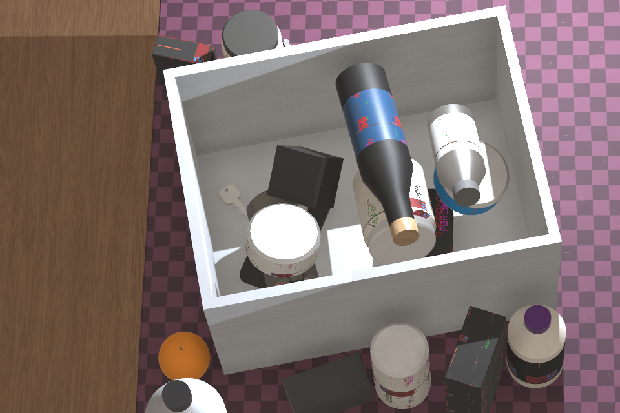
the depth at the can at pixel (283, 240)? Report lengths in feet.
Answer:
~8.4 feet
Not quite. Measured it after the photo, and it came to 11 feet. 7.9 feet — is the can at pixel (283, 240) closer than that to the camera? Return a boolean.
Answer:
false
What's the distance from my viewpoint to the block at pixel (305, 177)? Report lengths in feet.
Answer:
~11.1 feet
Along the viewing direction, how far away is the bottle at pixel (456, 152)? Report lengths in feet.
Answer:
~10.9 feet
